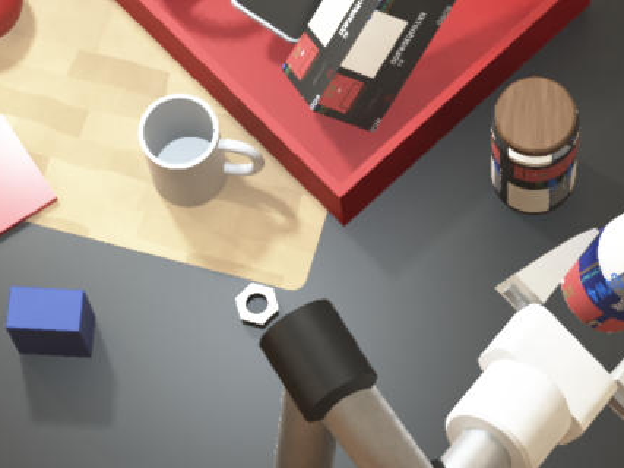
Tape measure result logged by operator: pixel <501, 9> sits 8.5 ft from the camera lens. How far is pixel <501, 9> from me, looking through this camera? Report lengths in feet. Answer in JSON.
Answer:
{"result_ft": 8.5}
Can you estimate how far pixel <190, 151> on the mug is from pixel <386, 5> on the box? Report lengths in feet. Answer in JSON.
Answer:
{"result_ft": 0.8}
